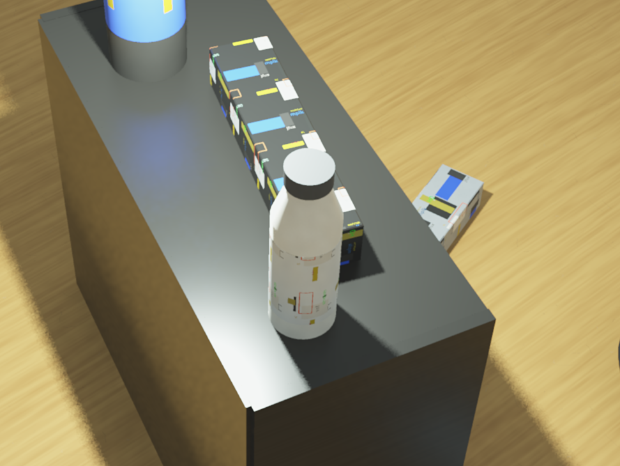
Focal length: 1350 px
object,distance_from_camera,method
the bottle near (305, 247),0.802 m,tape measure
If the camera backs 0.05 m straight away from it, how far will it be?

0.852 m

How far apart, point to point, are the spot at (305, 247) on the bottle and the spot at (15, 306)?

0.572 m

